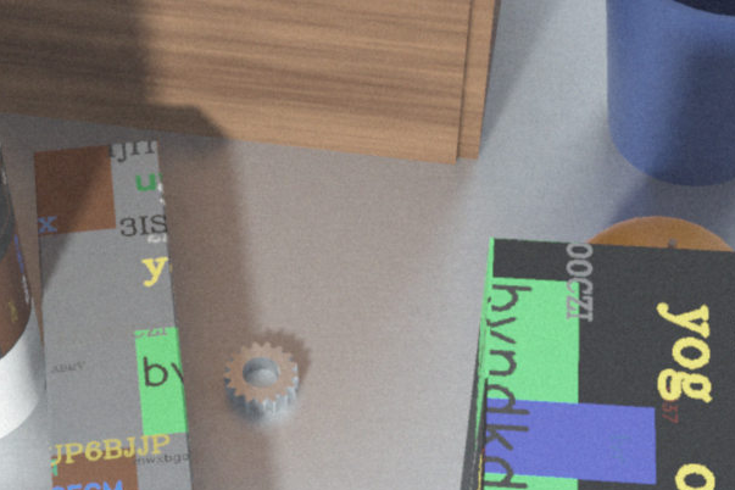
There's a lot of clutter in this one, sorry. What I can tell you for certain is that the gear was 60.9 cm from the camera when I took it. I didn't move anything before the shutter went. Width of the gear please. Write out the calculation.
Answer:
Depth = 60.9 cm (your figure)
Edges: (224, 379), (298, 379)
Apparent size = 298 - 224 = 74 px
Focal length ~ 1940 px
Real size = depth * apparent size / focal length = 60.9 * 74 / 1940 = 2.3 cm
